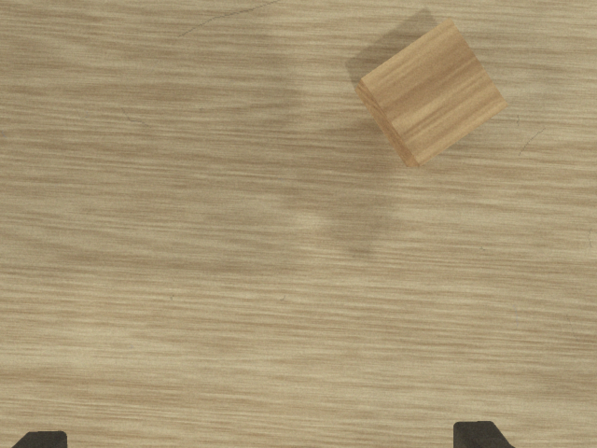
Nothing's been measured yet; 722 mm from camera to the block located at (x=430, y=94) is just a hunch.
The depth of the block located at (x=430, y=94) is 256 mm.
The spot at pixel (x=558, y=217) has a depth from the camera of 295 mm.
